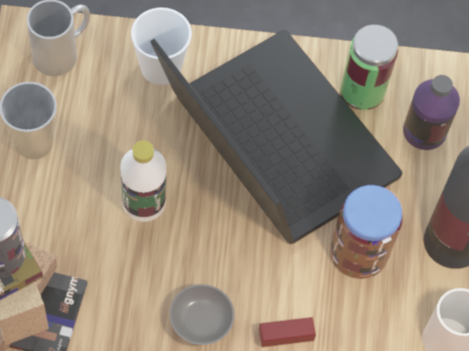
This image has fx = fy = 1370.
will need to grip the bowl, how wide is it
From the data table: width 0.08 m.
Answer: 0.08 m
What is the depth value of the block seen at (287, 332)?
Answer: 1.68 m
